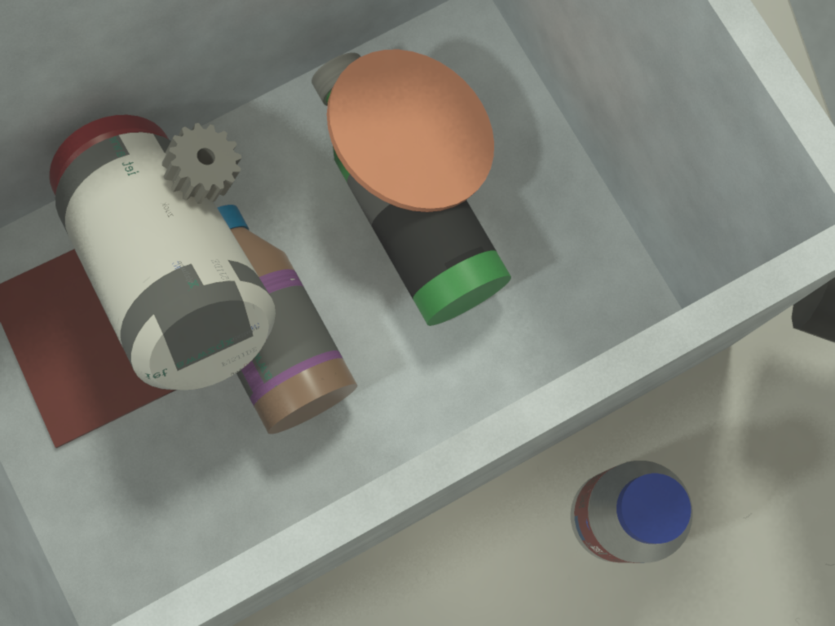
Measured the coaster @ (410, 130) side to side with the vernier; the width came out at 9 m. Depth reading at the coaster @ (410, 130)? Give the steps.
9 m can't be right, so I'll go by the picture.
Real span ~ 9.0 cm
Edges: (346, 67), (473, 193)
Span in the image = sqrt((473 - 346)**2 + (193 - 67)**2) = 179 px
Focal length ~ 1150 px
Distance = focal length * real span / span in the image = 1150 * 9.0 / 179 = 57.8 cm
